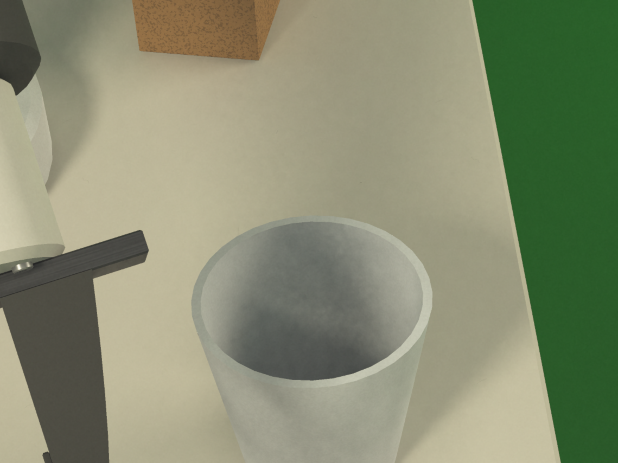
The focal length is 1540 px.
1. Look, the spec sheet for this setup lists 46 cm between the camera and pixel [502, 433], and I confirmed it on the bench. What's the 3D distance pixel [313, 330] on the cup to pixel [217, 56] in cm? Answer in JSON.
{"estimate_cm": 17.7}
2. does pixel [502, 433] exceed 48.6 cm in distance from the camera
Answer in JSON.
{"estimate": false}
